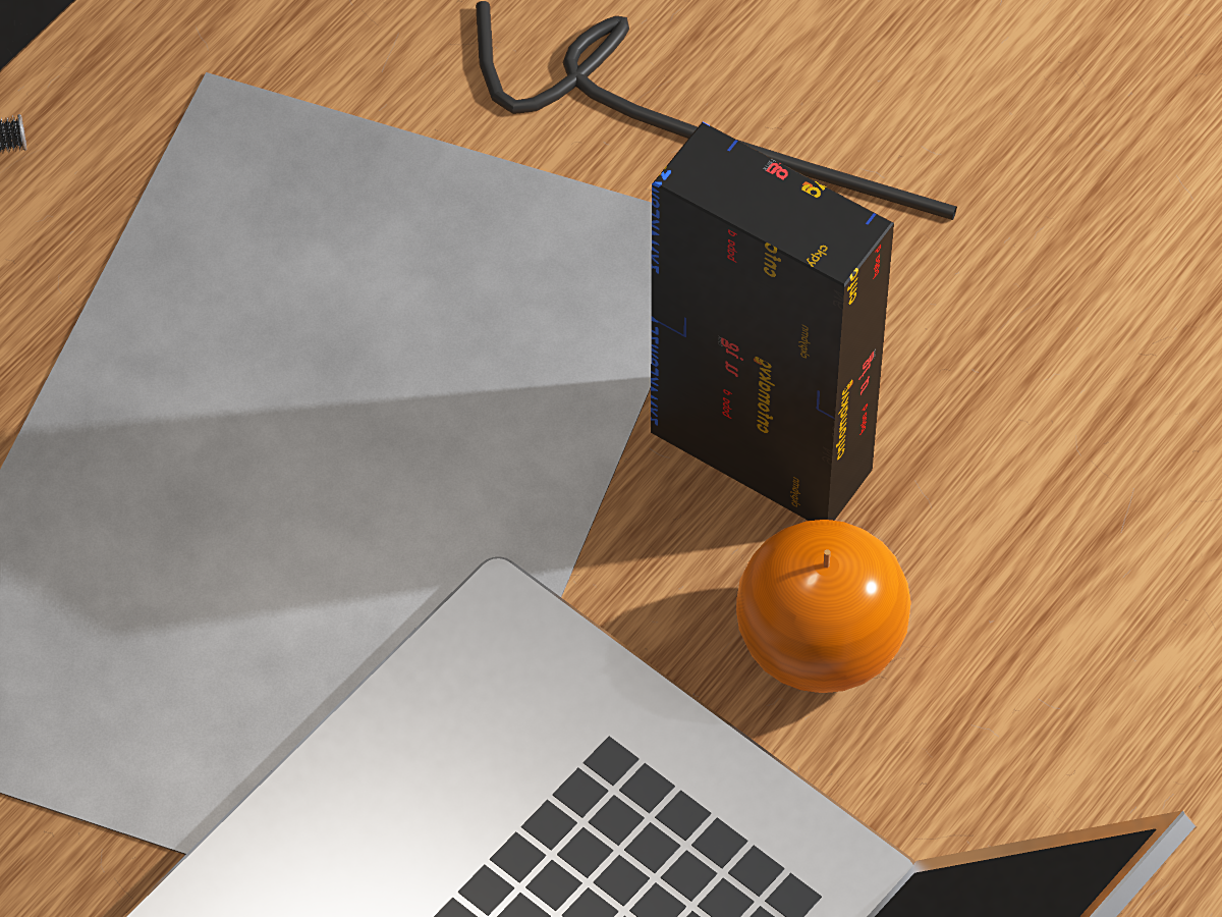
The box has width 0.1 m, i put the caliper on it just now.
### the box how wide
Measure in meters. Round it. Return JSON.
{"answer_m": 0.1}

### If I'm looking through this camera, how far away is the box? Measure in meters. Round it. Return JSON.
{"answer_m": 1.7}

